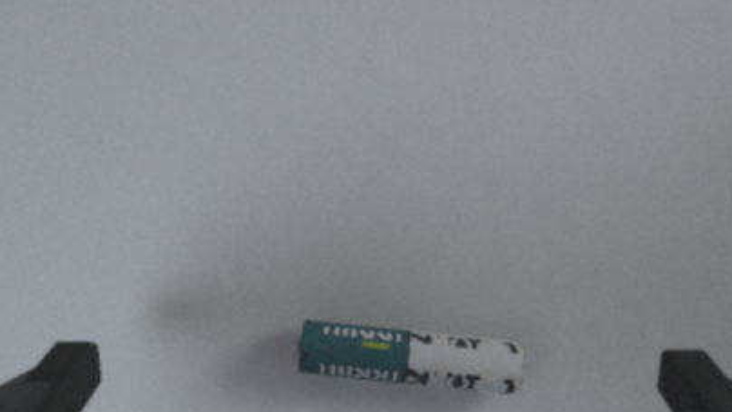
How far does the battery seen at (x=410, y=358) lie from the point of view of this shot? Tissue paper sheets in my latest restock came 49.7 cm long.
About 15.3 cm.
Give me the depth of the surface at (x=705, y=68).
Somewhere near 16.8 cm.
